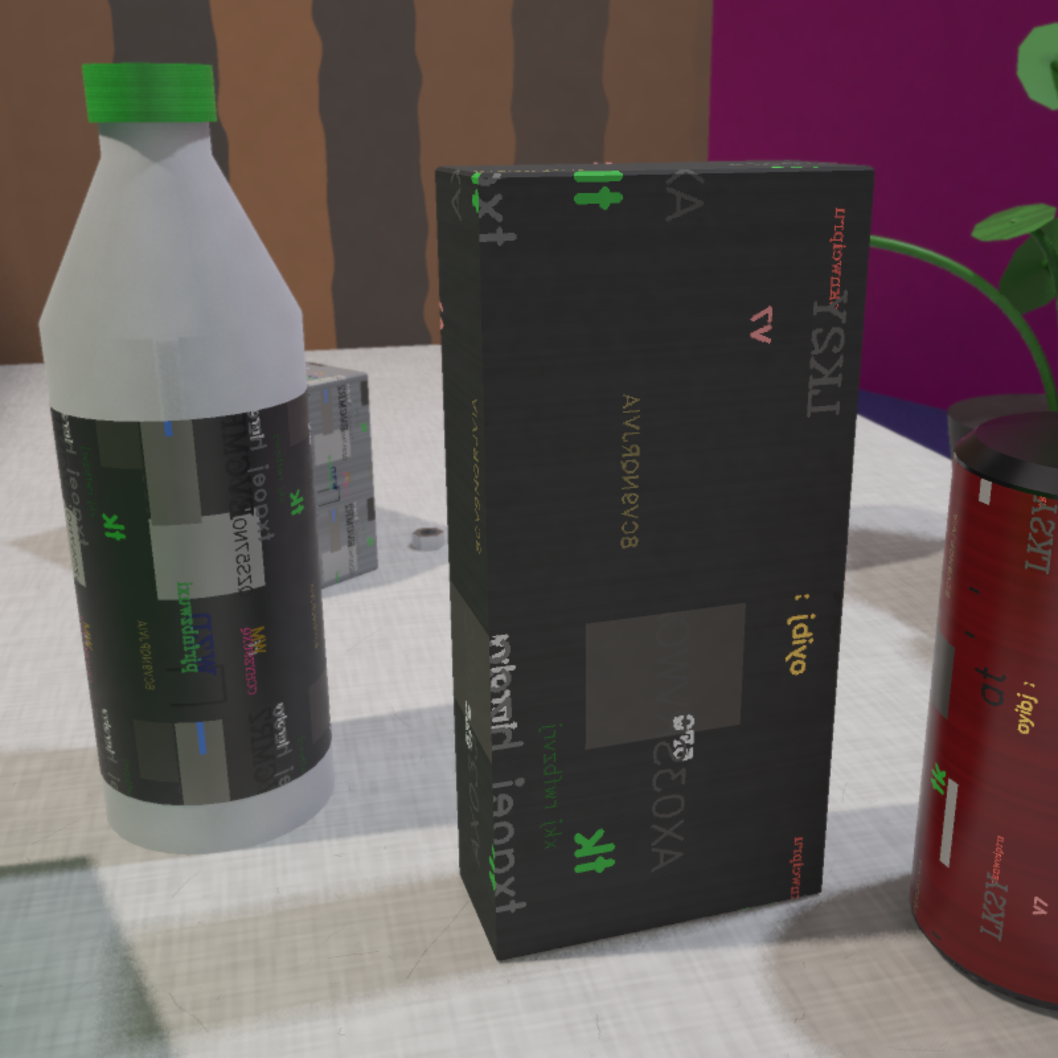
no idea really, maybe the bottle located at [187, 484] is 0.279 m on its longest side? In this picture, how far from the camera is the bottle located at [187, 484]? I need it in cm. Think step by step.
Physical size ≈ 19.9 cm
Opposite edges: (136, 64), (240, 848)
Size in the image = √((240 - 136)² + (848 - 64)²) = 791 px
Focal length ≈ 1240 px
Distance from the camera = focal length × physical size / size in the image = 1240 × 19.9 / 791 = 31.2 cm
